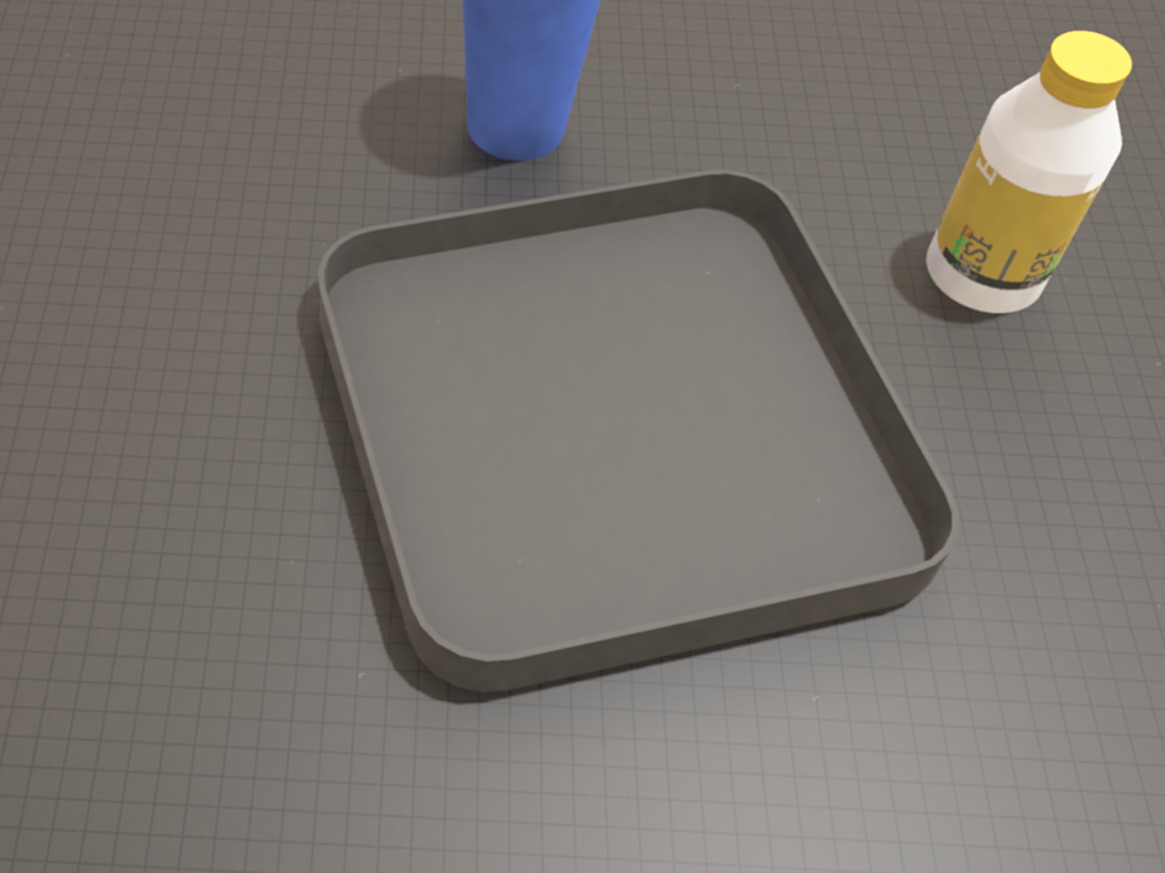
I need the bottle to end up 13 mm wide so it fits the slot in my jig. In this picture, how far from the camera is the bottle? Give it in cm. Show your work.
Physical size: about 5.2 cm
Opposite edges: (978, 140), (1092, 201)
Size in the image = sqrt((1092 - 978)^2 + (201 - 140)^2) = 129 px
Focal length: about 1510 px
Distance from the camera = focal length * physical size / size in the image = 1510 * 5.2 / 129 = 60.9 cm
